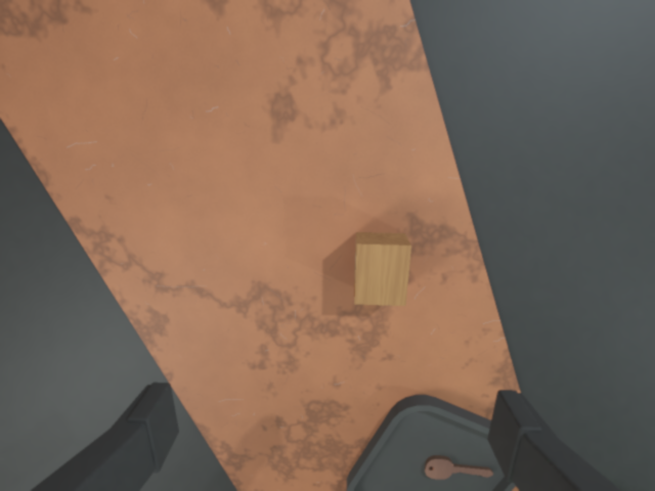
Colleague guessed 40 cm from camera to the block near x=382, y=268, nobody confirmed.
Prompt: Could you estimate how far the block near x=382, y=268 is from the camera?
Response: around 20.1 cm

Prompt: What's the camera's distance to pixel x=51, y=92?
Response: around 20.3 cm

